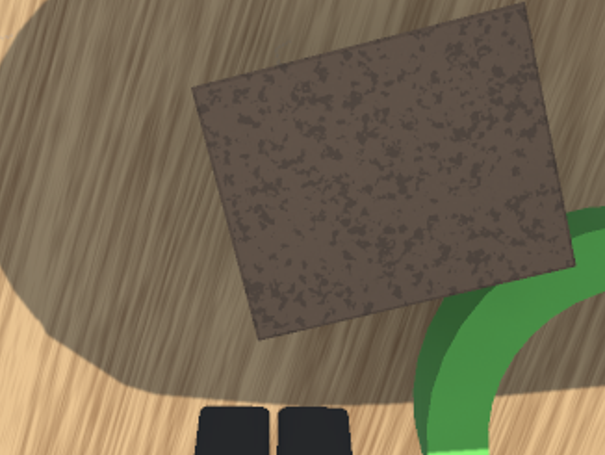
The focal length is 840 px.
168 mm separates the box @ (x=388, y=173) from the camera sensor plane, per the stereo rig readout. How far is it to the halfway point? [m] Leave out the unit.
0.084
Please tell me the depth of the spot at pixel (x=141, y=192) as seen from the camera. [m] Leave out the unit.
0.223
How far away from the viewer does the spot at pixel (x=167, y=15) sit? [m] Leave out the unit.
0.215
